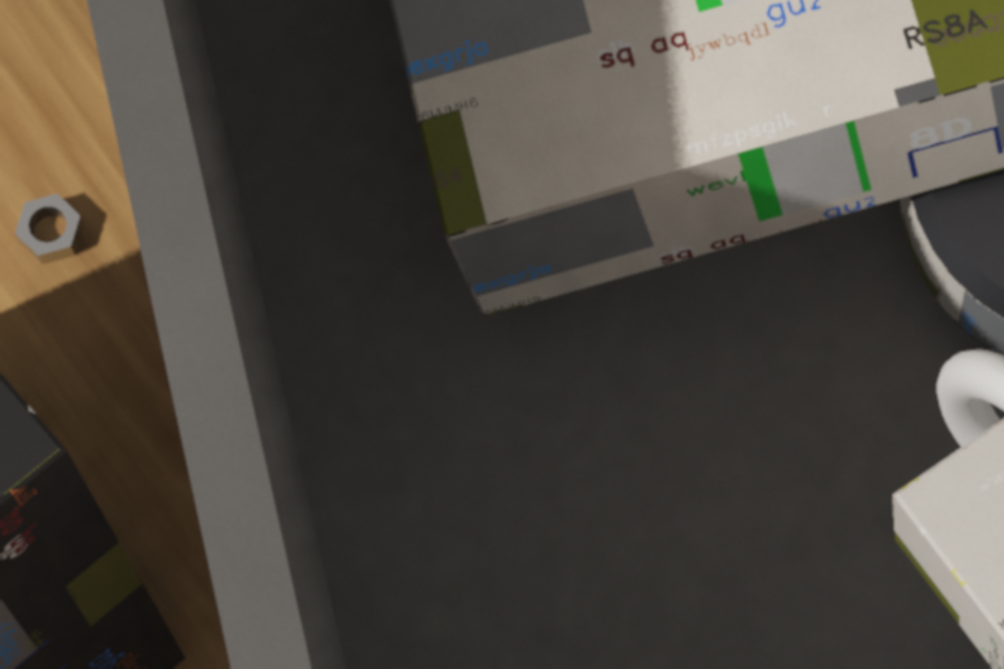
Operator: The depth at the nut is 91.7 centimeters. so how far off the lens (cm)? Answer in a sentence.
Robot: It's 91.7 centimeters away.
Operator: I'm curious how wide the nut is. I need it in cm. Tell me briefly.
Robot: 1.6 centimeters wide.
